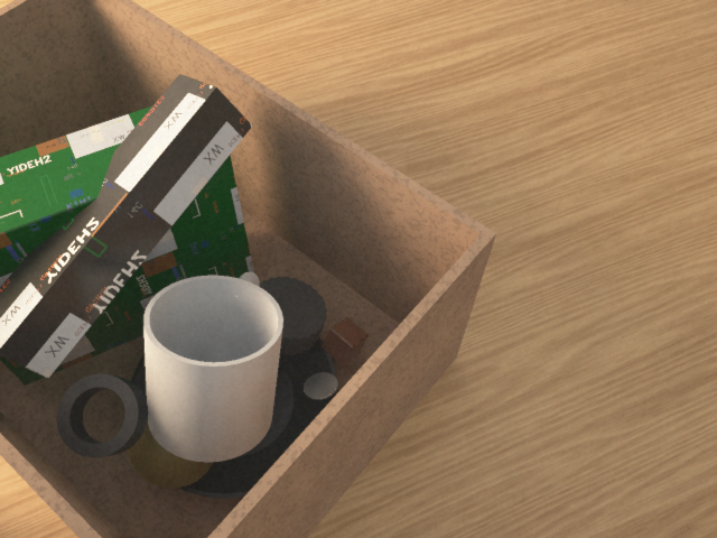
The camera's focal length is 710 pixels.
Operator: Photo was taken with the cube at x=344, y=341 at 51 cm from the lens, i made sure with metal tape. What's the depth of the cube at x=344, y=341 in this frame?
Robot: 51 cm
